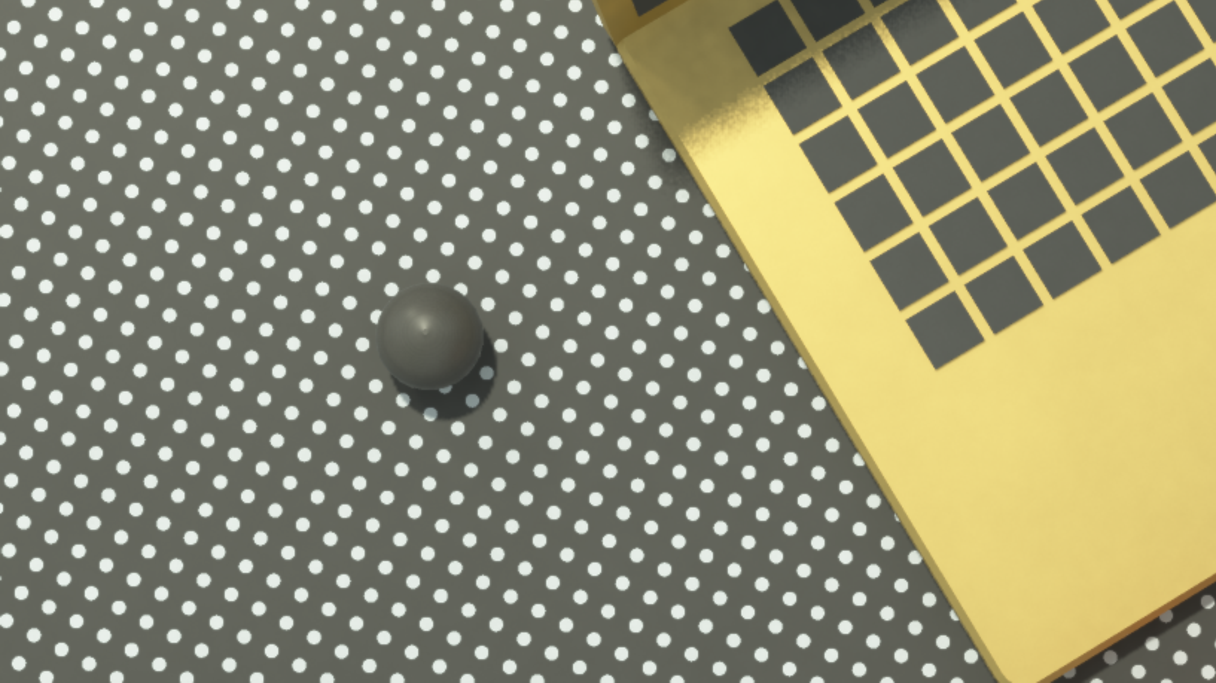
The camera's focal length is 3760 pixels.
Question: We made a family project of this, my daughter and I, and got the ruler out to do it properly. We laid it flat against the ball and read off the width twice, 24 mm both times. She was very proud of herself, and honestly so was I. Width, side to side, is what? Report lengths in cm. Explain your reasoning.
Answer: Real size = 2.4 cm (from the question)
So the width is 2.4 cm.
